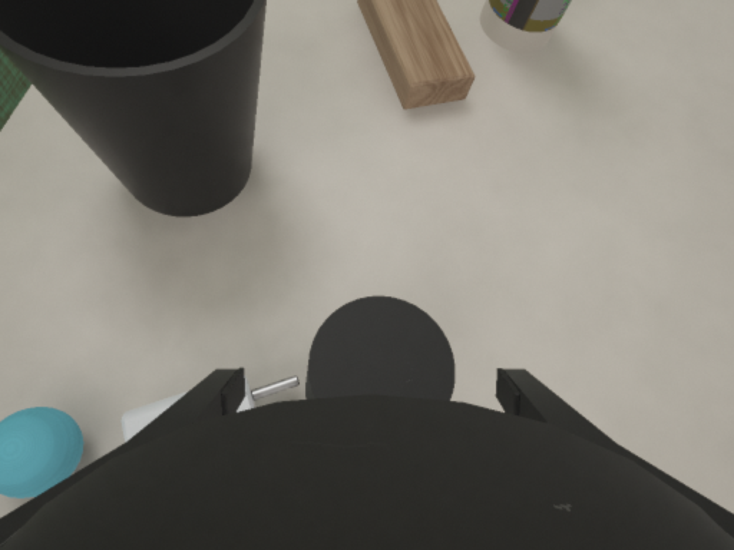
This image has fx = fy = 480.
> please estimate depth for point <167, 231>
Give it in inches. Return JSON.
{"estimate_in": 8.6}
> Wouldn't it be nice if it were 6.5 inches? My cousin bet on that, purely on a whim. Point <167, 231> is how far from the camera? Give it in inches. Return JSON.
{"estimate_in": 8.6}
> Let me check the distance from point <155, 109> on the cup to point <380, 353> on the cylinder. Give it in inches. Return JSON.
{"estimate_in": 4.1}
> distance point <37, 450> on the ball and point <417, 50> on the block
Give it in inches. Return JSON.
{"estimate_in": 9.6}
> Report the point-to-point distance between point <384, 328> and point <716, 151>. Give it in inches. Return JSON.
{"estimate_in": 9.9}
